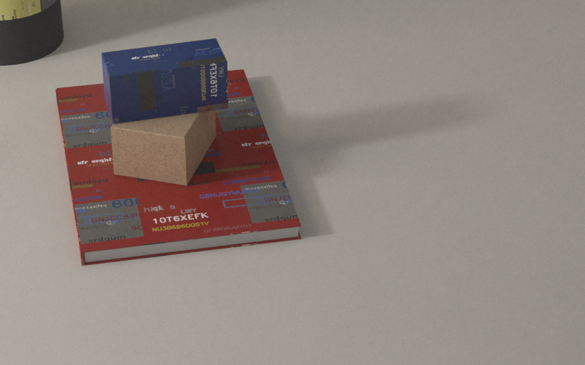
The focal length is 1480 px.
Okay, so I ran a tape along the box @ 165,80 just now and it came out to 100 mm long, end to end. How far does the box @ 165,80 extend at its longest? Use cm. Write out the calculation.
True span = 10.0 cm (your figure)
So the length is 10.0 cm.
